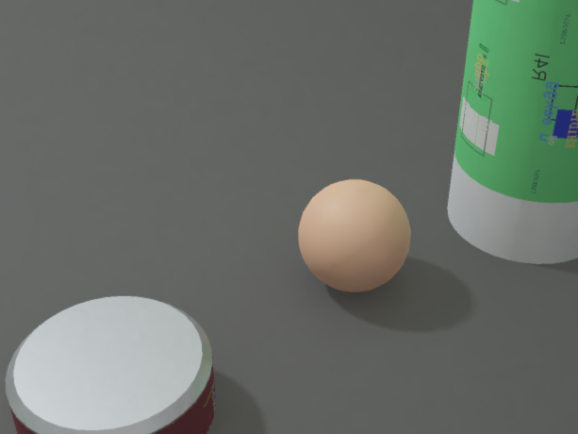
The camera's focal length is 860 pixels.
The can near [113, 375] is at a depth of 0.35 m.
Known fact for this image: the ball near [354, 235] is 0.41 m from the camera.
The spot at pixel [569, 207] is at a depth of 0.44 m.
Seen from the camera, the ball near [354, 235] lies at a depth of 0.41 m.
